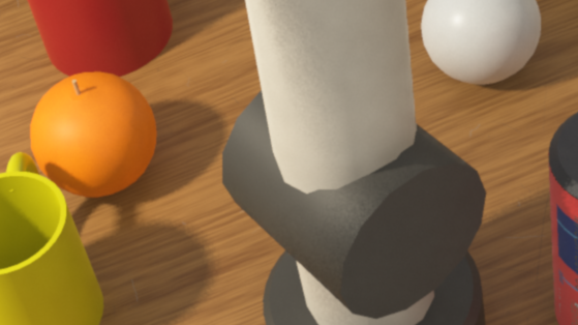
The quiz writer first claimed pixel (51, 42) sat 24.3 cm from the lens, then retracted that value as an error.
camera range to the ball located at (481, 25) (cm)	83.6
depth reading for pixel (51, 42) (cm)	92.8
